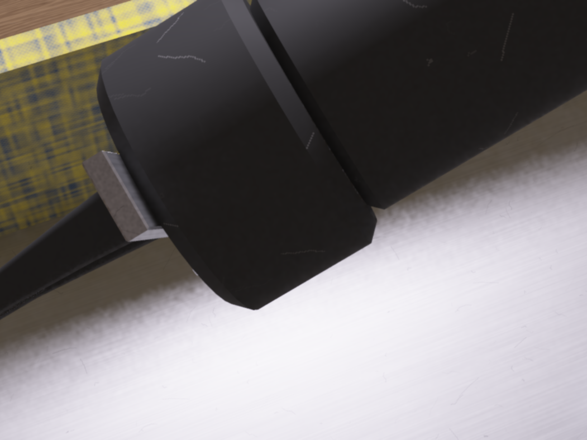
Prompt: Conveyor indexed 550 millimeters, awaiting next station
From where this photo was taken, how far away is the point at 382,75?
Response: 245 millimeters.

